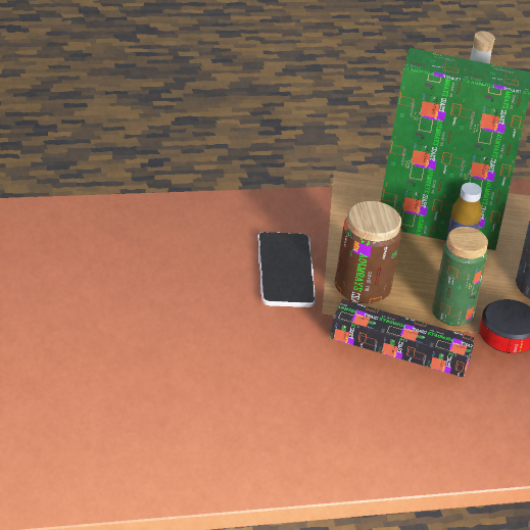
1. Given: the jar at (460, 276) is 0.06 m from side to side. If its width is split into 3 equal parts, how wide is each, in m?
0.02 m.
